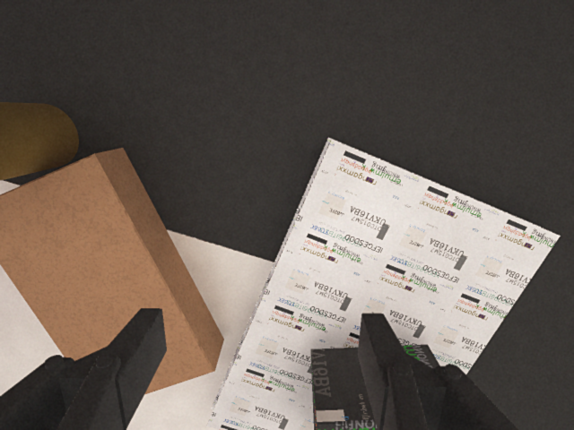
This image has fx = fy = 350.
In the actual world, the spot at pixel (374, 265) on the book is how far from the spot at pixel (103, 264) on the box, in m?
0.154 metres

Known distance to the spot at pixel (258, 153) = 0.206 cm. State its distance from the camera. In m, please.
It looks closer to 0.206 metres, so I'd double-check that 0.206 cm.

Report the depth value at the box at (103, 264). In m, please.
0.19 metres

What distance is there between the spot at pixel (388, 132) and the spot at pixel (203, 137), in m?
0.108 metres

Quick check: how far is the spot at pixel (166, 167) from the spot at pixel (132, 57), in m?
0.062 metres

